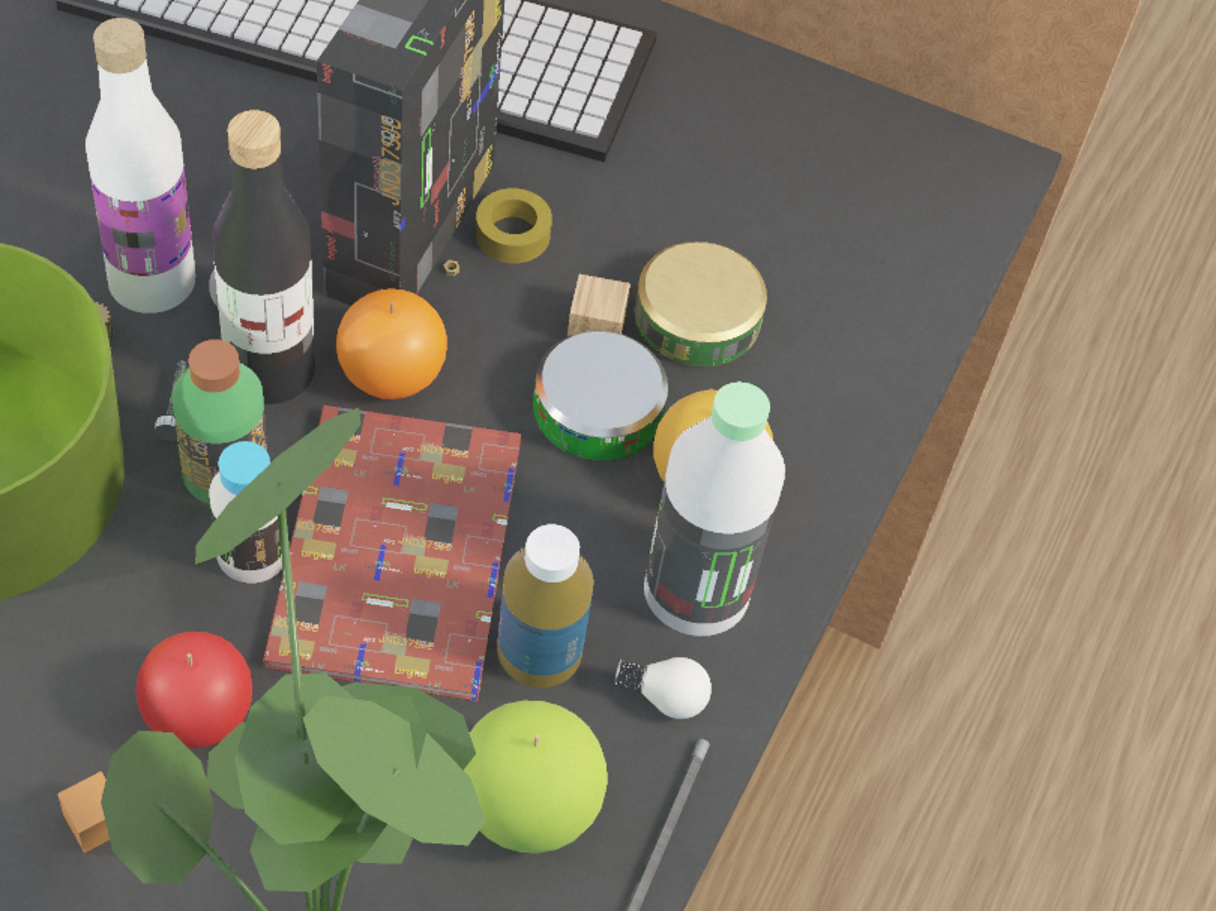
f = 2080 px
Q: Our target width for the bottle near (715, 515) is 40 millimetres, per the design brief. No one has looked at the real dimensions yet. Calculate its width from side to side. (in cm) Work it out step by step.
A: Depth ≈ 117.5 cm
Opposite edges: (662, 497), (772, 520)
Span in pixels = √((772 - 662)² + (520 - 497)²) = 112 px
Physical span = depth · span in pixels / focal length = 117.5 · 112 / 2080 = 6.3 cm
